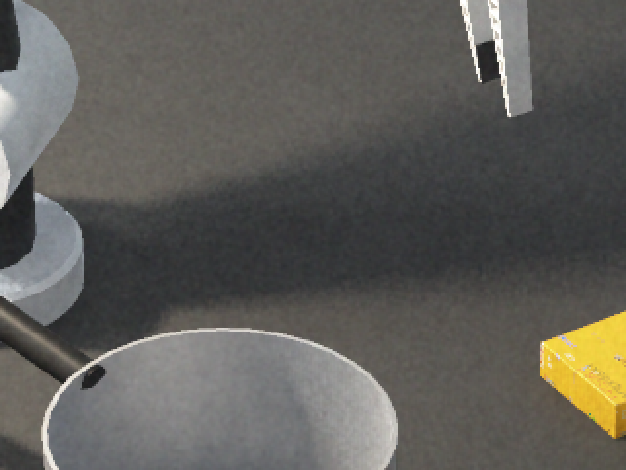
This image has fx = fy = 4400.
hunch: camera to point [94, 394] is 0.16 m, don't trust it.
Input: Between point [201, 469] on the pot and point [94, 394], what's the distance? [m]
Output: About 0.1 m
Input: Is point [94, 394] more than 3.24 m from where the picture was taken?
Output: No
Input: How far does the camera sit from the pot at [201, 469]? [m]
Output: About 2.6 m
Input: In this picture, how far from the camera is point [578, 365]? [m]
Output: About 2.67 m
